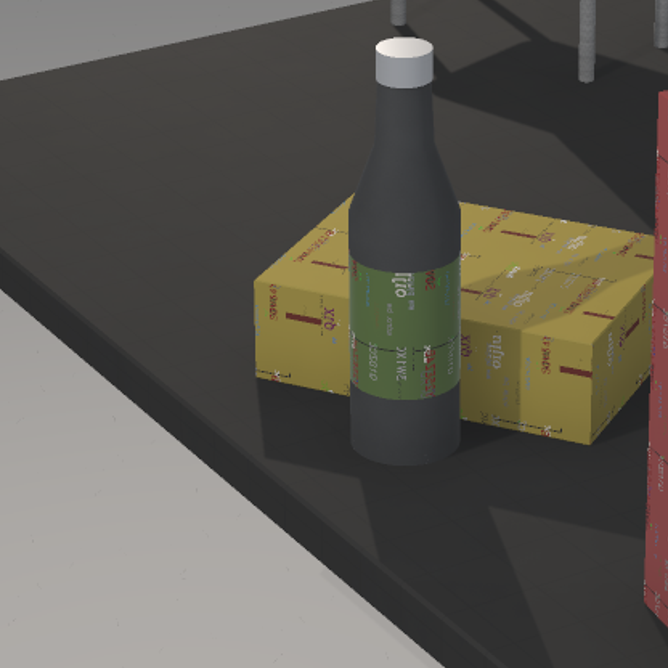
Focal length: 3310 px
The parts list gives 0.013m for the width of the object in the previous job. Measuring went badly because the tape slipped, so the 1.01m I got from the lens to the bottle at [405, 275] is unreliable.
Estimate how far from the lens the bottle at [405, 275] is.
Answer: 1.75m
